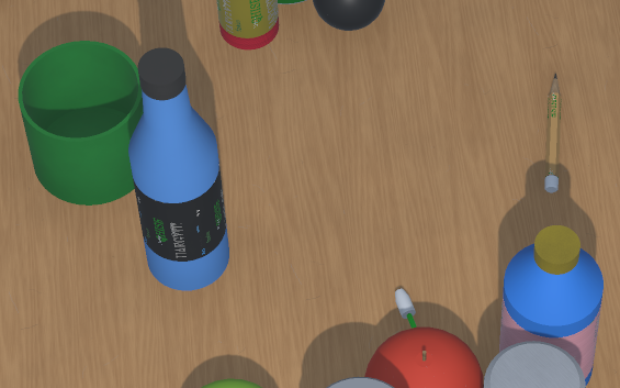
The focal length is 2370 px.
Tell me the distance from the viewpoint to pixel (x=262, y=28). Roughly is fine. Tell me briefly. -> Pixel (x=262, y=28) sits about 6 ft away.
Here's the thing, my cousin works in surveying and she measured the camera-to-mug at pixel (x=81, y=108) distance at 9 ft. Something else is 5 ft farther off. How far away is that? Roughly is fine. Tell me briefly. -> That comes to 14 ft.
